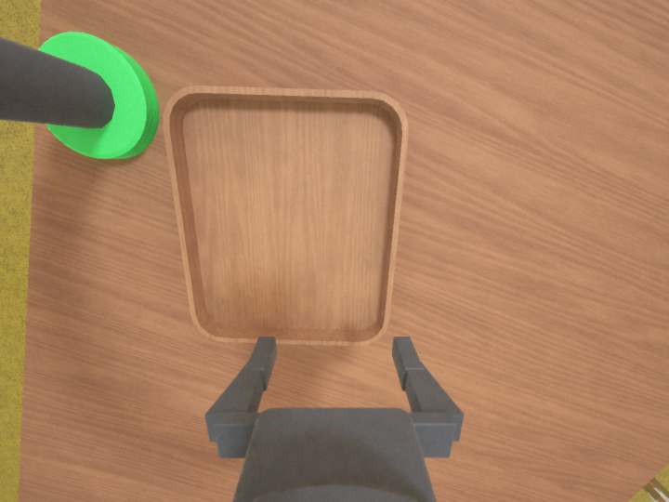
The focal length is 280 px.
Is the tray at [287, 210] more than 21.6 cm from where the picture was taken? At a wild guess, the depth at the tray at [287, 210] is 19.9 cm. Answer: yes
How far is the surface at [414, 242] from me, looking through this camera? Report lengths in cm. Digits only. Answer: 27.2
